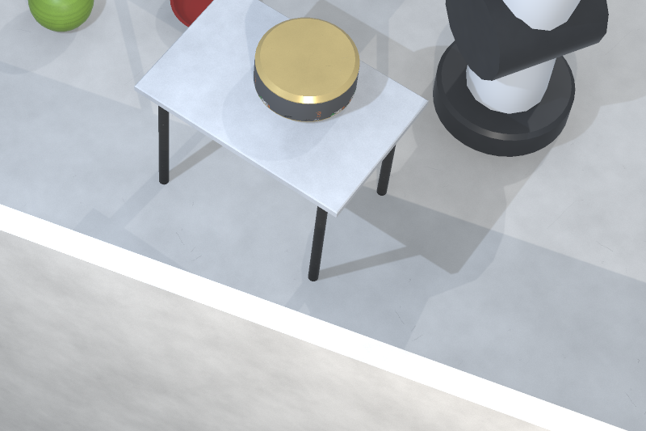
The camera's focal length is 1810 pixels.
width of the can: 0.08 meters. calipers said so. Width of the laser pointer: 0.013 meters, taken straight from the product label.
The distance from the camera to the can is 1.4 meters.
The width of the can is 0.08 meters.
